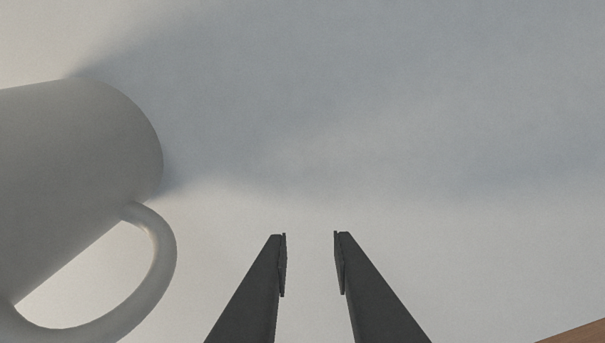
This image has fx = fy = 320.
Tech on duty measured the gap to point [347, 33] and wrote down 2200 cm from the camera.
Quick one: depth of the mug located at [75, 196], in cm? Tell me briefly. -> 11.2 cm or so.
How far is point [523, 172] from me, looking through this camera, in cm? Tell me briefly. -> Approximately 13.4 cm.
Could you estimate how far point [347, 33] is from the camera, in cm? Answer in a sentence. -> It looks closer to 12.4 cm, so I'd double-check that 2200 cm.
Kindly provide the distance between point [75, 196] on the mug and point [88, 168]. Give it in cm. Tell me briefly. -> approx 1.2 cm
